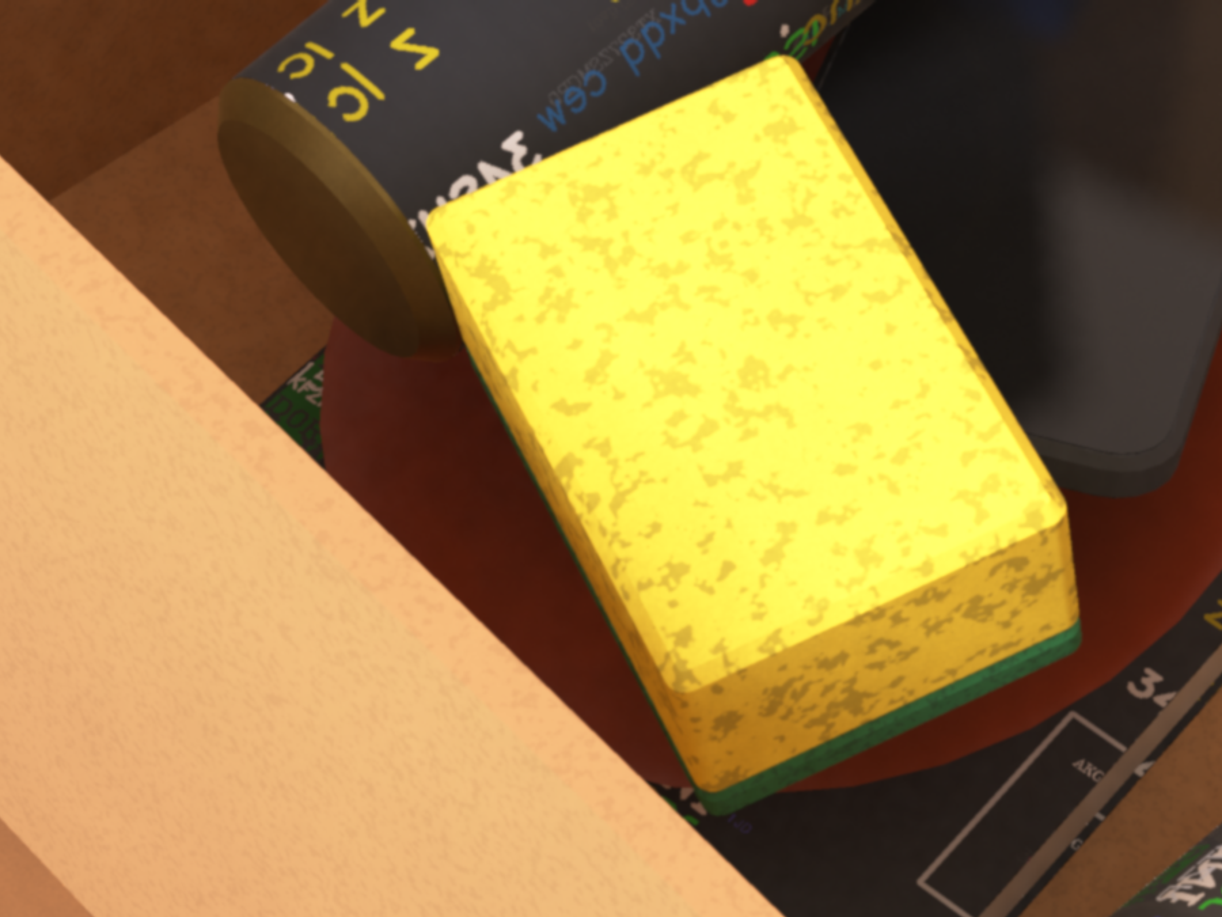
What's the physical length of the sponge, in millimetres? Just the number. 95
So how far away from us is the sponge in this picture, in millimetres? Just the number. 563
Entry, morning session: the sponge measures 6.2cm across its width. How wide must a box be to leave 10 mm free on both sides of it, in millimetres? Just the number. 82
